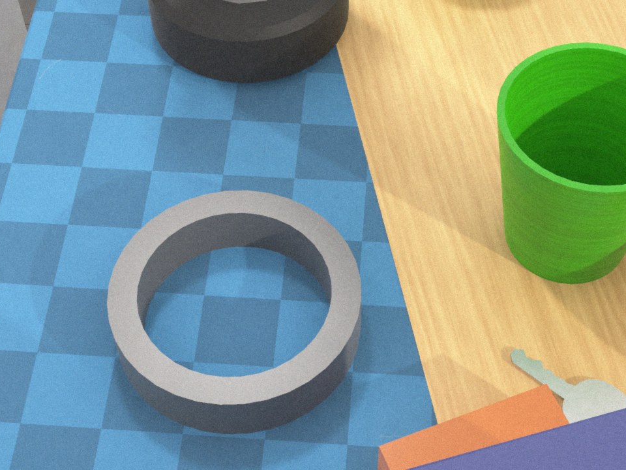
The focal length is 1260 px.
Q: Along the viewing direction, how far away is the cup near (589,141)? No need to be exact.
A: 52cm.
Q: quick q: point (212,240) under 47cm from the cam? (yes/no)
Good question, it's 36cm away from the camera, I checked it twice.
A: Yes.
